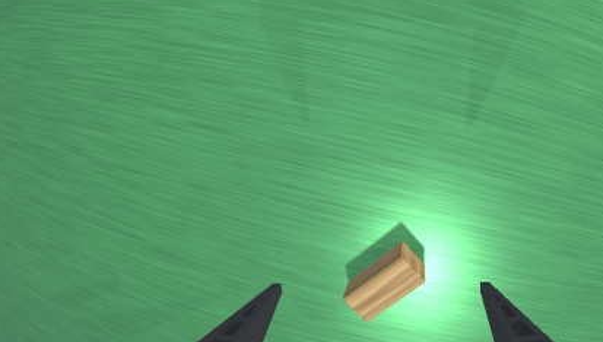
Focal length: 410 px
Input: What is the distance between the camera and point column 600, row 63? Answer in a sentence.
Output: The camera is separated from point column 600, row 63 by 8 inches.
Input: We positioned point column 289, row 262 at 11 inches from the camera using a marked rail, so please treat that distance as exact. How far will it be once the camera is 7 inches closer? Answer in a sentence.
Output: That comes to 4 inches.
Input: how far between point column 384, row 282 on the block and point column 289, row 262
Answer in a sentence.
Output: A straight line from point column 384, row 282 on the block to point column 289, row 262 would be 3 inches long.
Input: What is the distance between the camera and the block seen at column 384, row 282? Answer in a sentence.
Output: The camera is separated from the block seen at column 384, row 282 by 9 inches.
